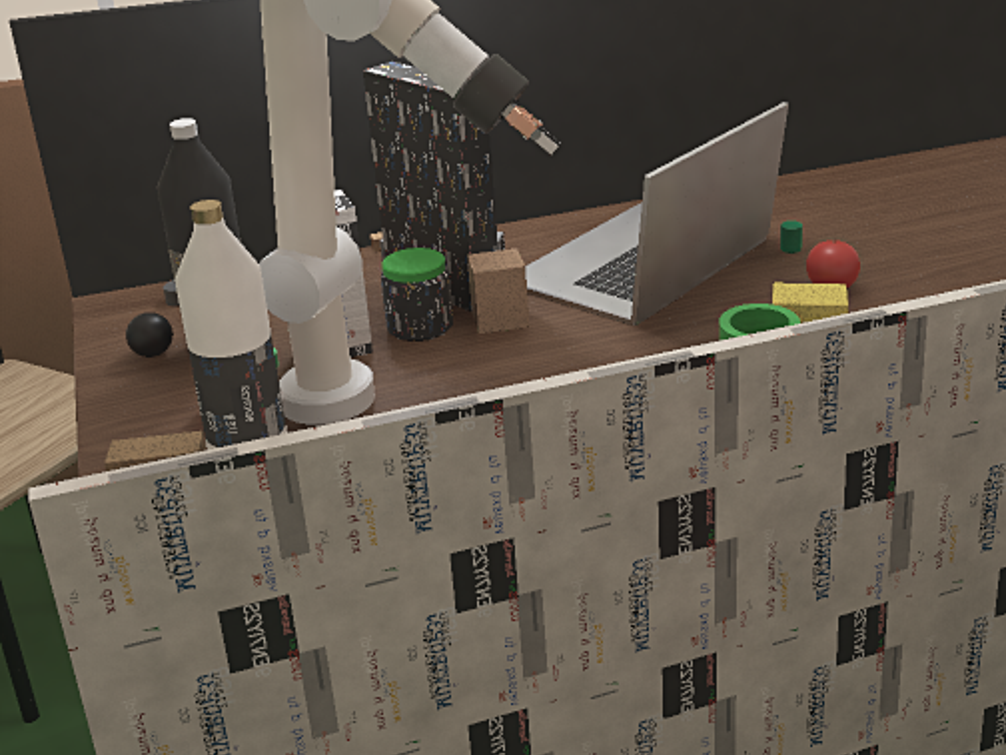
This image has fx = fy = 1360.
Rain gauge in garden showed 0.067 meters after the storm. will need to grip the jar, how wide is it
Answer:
The width across the jar works out to 0.09 meters.
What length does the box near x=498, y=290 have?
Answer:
The span of the box near x=498, y=290 along its longest direction is 0.1 meters.
